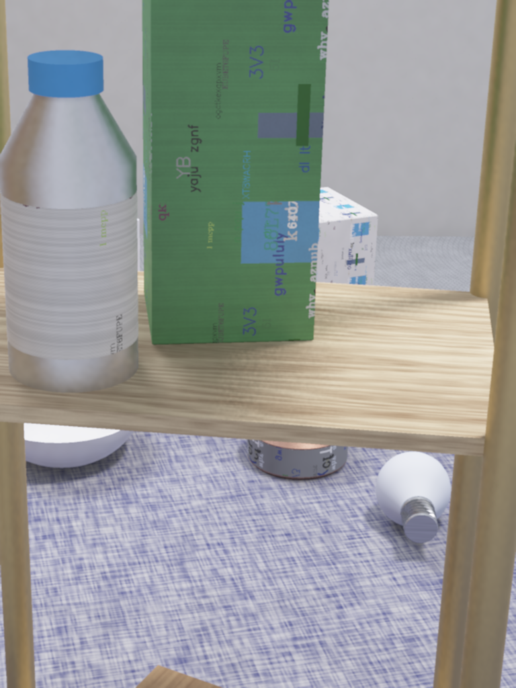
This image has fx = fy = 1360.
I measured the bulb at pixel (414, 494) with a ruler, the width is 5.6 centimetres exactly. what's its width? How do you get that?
True size = 5.6 cm (as stated)
Answer: 5.6 cm
